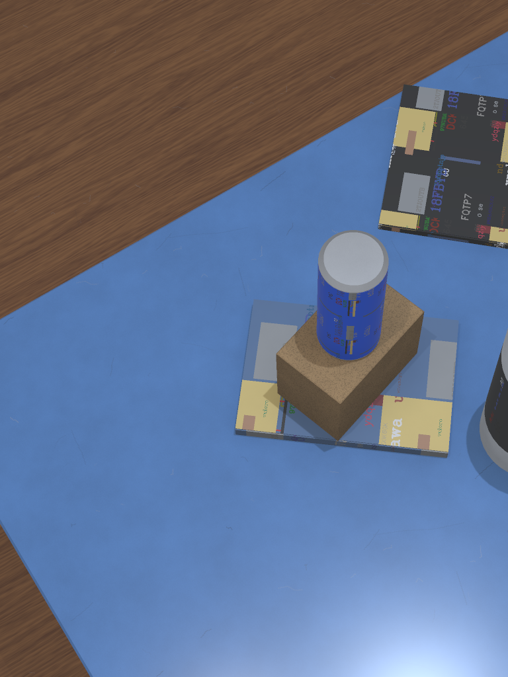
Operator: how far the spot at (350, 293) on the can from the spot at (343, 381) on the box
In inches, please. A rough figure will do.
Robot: 5
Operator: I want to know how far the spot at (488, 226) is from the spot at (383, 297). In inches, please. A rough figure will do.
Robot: 10
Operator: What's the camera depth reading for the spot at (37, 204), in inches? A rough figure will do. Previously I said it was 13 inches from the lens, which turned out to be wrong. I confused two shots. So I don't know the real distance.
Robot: 94
